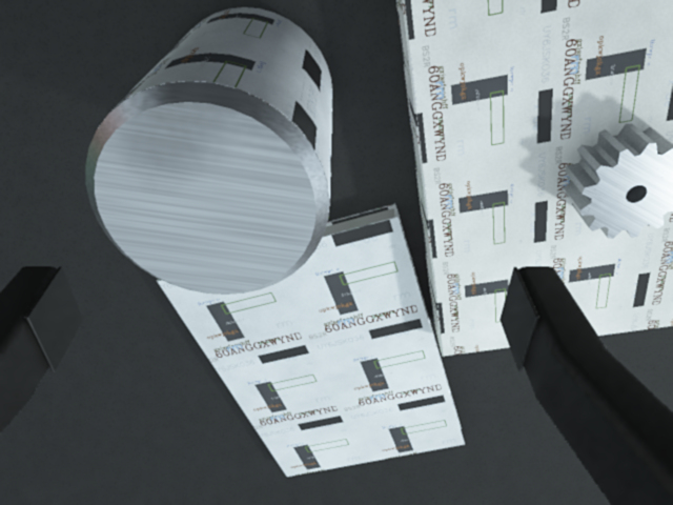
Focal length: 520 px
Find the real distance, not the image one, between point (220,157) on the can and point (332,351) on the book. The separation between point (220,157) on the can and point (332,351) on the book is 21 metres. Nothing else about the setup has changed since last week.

That 21 metres doesn't fit this picture. I'd estimate 0.205 metres.

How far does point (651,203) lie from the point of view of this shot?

Estimated at 0.221 metres.

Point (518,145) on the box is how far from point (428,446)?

That's roughly 0.249 metres.

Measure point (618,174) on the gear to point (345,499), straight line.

approx 0.363 metres

